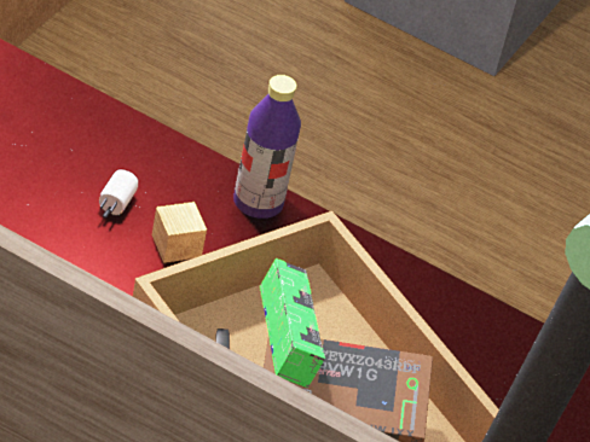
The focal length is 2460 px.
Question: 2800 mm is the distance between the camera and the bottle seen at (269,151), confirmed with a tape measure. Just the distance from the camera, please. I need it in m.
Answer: 2.8 metres.

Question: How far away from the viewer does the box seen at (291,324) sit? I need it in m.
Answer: 2.58 metres.

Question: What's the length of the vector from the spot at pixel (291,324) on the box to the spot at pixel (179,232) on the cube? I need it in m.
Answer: 0.25 metres.

